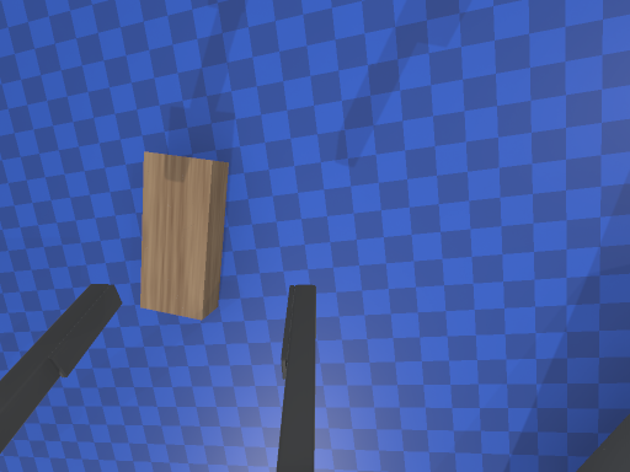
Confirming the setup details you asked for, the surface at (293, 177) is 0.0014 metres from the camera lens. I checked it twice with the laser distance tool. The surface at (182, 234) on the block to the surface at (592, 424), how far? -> Approx. 0.245 metres
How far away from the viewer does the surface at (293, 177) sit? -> Roughly 0.175 metres. The 0.0014 metres figure must have the wrong number or unit.
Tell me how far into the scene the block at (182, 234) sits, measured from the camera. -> Approx. 0.171 metres
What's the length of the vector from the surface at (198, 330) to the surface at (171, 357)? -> Approx. 0.03 metres
